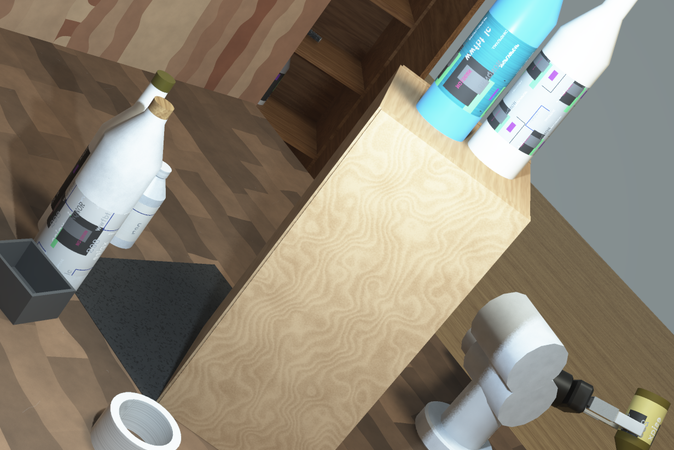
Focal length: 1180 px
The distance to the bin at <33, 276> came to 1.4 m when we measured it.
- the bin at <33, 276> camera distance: 1.4 m
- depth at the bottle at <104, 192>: 1.4 m
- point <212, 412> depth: 1.4 m
